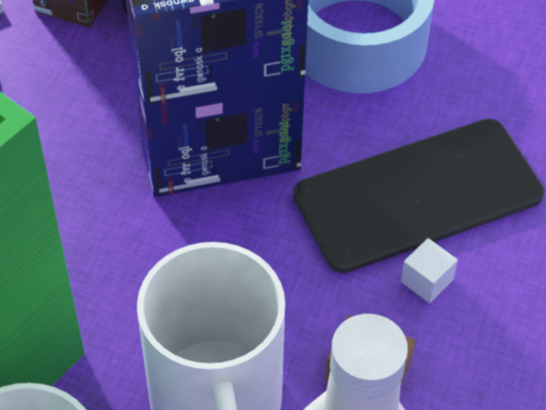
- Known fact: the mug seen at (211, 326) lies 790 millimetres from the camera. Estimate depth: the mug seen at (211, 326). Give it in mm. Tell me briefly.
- According to the information above, 790 millimetres.
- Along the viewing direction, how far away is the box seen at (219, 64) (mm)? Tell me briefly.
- That's 779 millimetres.
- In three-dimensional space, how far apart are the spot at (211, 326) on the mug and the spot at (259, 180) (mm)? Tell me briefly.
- I get 125 millimetres.
